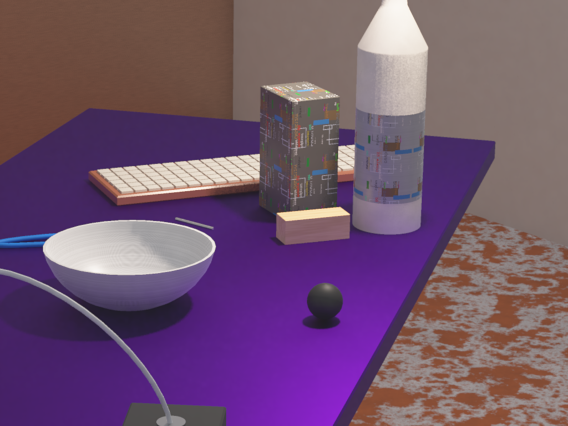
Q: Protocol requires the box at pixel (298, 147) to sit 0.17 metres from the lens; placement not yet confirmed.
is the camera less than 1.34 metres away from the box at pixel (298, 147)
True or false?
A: false
